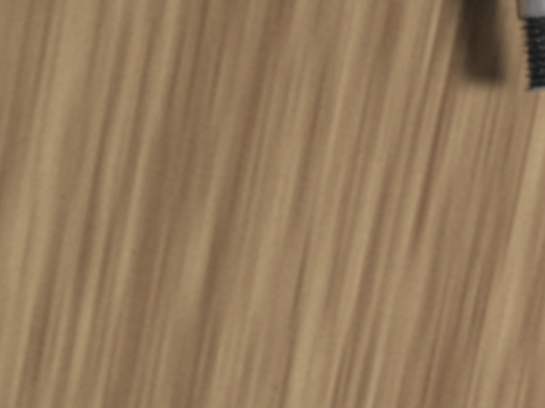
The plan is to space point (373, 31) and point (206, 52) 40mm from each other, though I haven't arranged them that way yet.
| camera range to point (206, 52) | 203mm |
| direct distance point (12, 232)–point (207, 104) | 53mm |
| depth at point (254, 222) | 209mm |
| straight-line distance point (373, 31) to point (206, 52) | 41mm |
